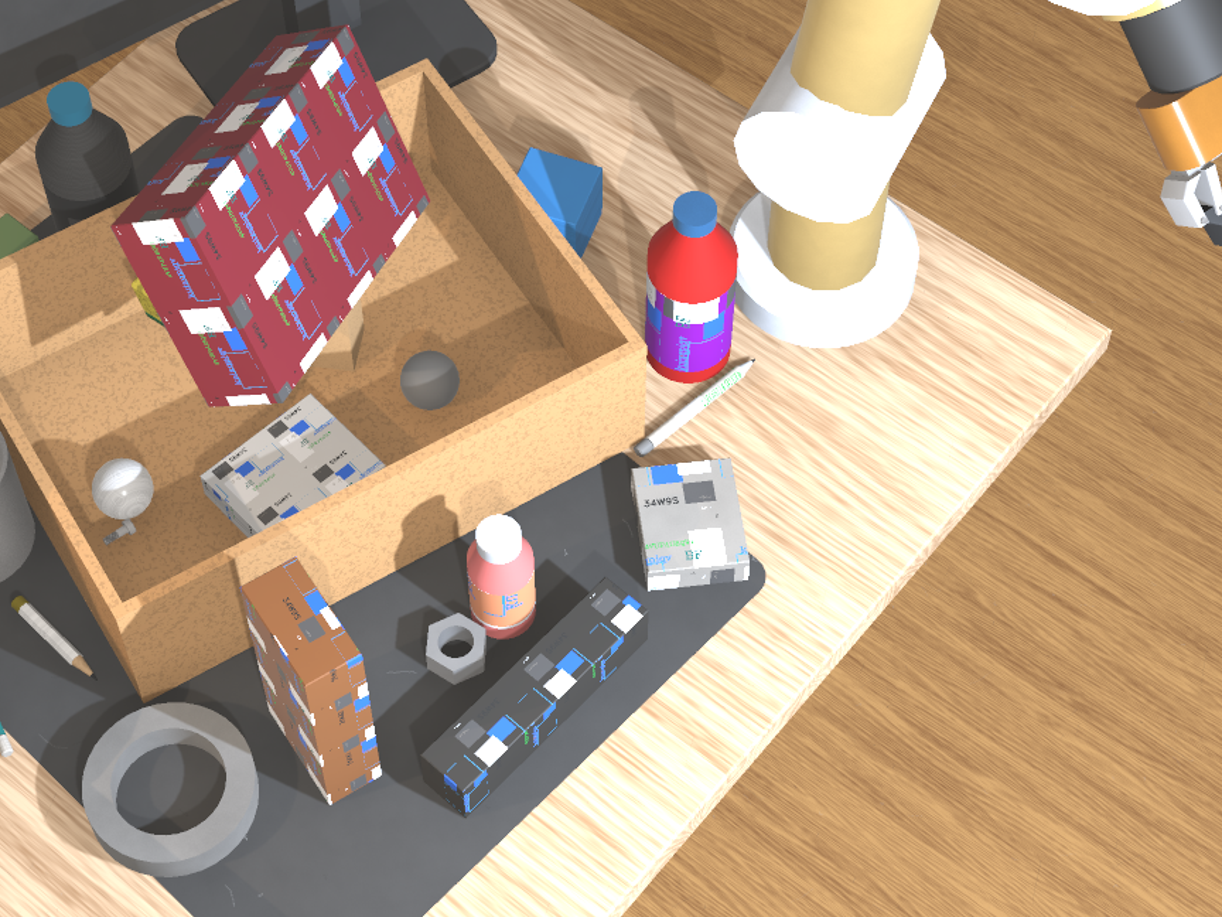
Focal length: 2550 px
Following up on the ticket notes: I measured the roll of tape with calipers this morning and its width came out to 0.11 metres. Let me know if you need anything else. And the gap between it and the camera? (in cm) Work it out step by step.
Actual span = 11.0 cm, as given
Endpoints: (86, 815), (253, 765)
Span in the image = sqrt((253 - 86)^2 + (815 - 765)^2) = 174 px
Depth = focal length * actual span / span in the image = 2550 * 11.0 / 174 = 161.2 cm
